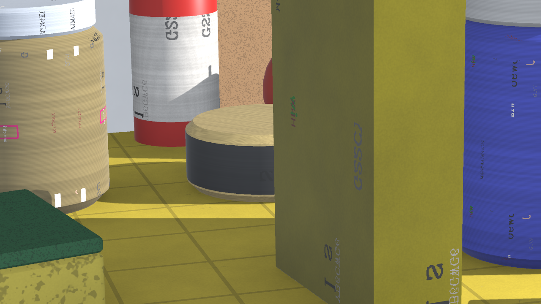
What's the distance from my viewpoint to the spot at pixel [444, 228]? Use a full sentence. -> The spot at pixel [444, 228] is at a depth of 53.5 centimeters.
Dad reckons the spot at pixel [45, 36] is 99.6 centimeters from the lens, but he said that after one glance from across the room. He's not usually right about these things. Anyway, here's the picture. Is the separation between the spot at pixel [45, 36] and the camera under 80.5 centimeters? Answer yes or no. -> yes
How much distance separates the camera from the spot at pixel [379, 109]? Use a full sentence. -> The spot at pixel [379, 109] is at a depth of 51.3 centimeters.
